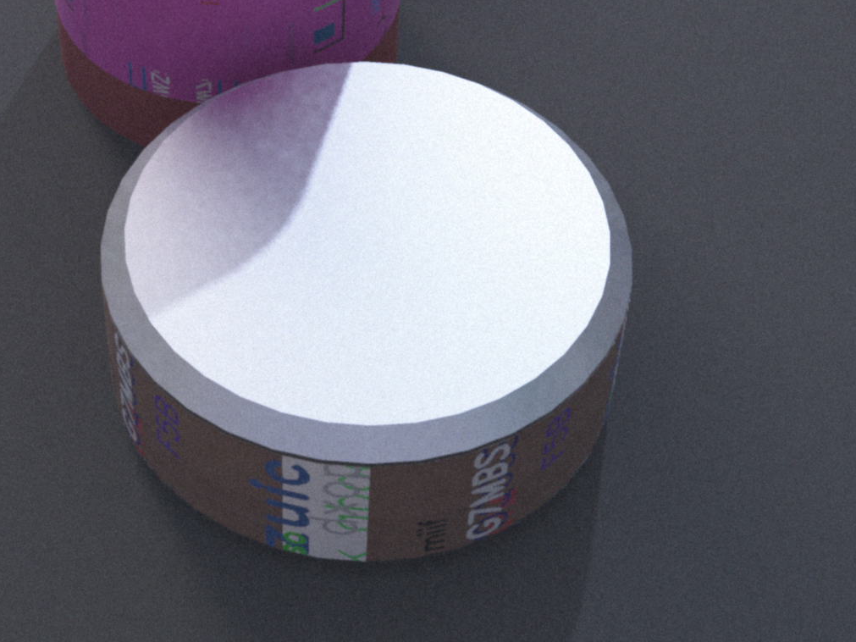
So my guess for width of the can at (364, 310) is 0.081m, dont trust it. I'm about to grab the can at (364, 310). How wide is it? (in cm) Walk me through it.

Distance ≈ 33.7 cm
Edge pixels: (105, 312), (626, 312)
Size in the image = 626 - 105 = 521 px
Focal length ≈ 2160 px
True size = distance · size in the image / focal length = 33.7 · 521 / 2160 = 8.1 cm
